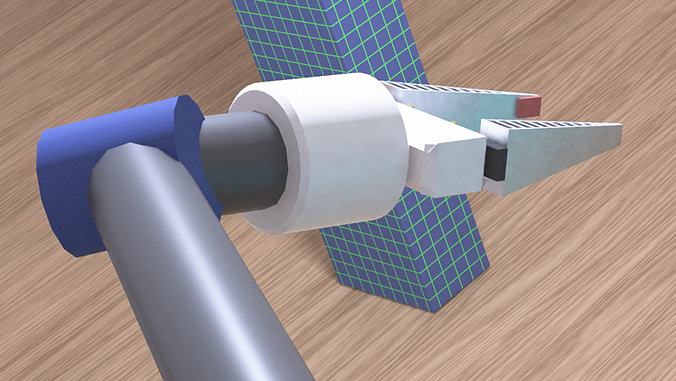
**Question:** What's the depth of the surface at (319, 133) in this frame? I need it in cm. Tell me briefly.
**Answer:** Roughly 92.4 cm from the viewpoint.

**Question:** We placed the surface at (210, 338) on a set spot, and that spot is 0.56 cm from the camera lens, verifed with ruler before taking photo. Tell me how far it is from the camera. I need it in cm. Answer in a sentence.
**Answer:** That 0.56 cm doesn't fit this picture. I'd estimate 67.8 cm.

